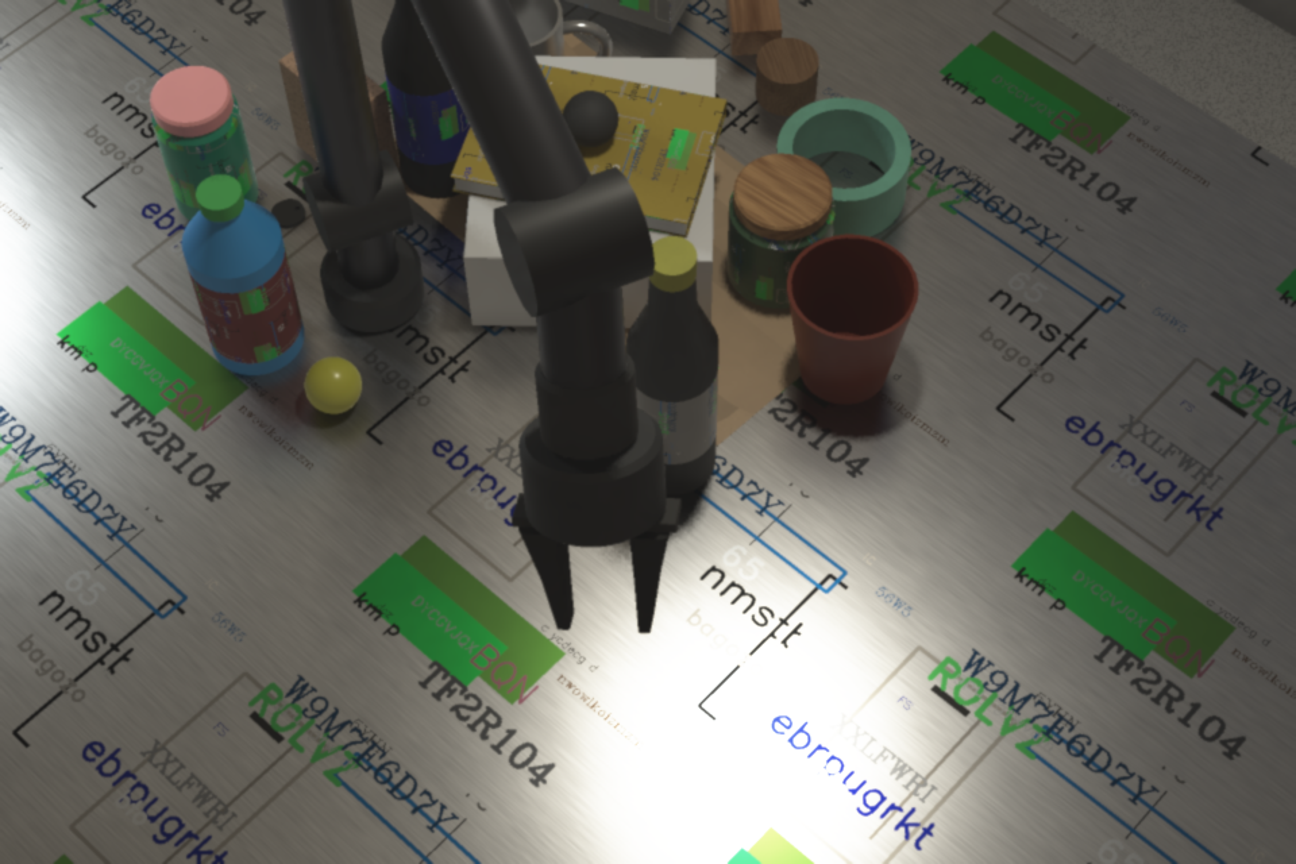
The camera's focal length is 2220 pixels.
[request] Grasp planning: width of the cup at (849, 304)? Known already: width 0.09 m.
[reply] 0.09 m.
